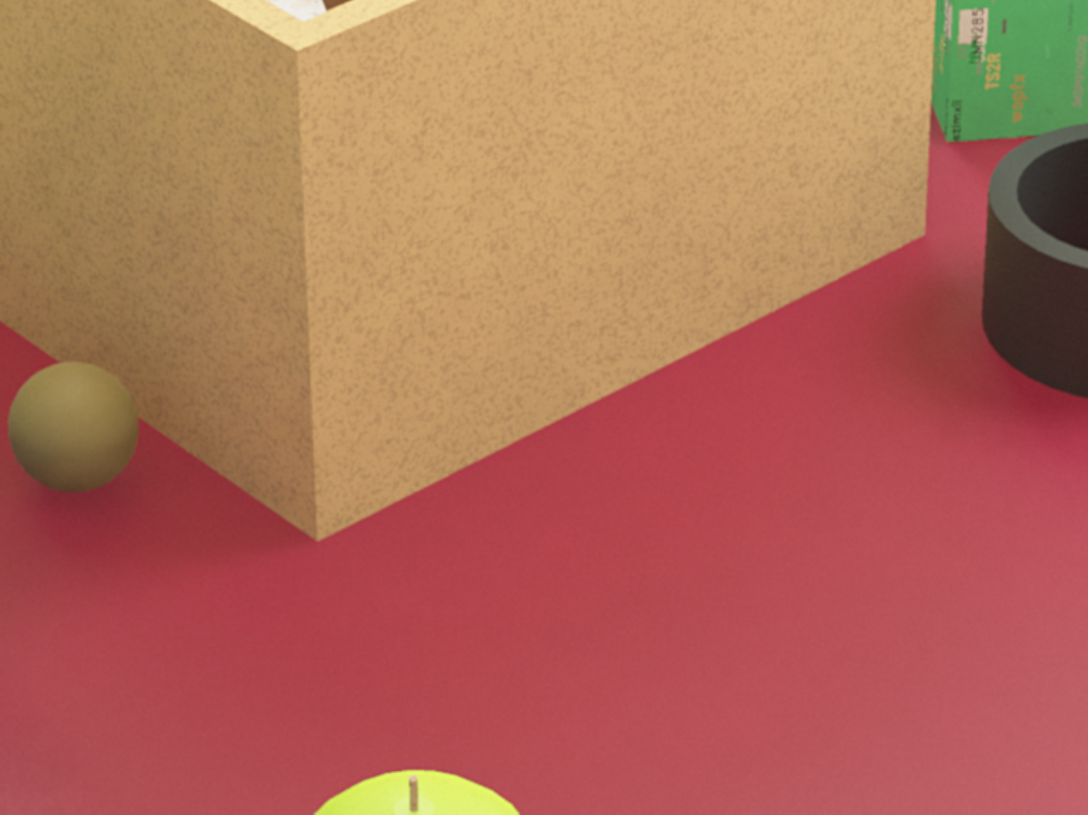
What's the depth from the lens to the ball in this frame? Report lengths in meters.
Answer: approx. 1.35 metres
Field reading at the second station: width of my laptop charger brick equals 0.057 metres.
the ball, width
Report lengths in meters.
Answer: approx. 0.04 metres
